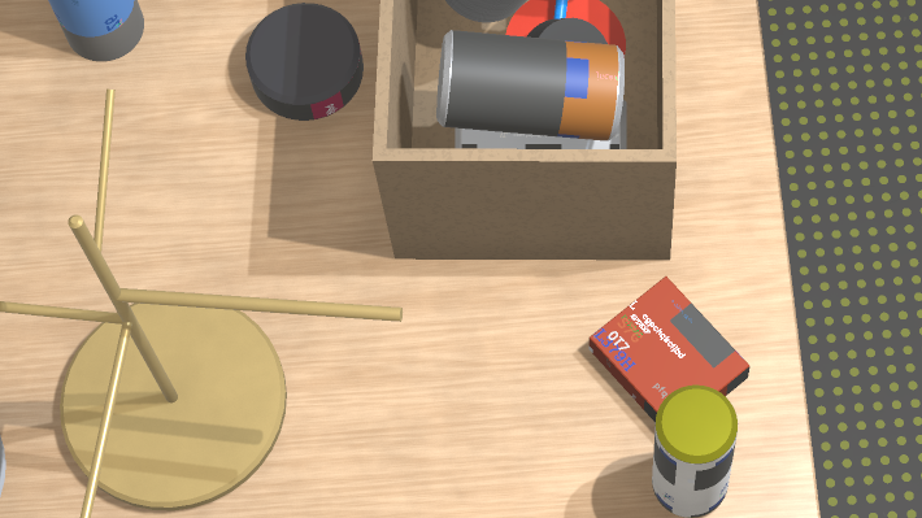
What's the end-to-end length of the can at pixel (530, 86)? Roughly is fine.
12 cm.

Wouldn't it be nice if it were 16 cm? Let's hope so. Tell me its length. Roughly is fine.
12 cm.

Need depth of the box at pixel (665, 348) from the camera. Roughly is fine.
158 cm.

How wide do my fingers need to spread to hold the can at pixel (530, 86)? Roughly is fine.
6 cm.

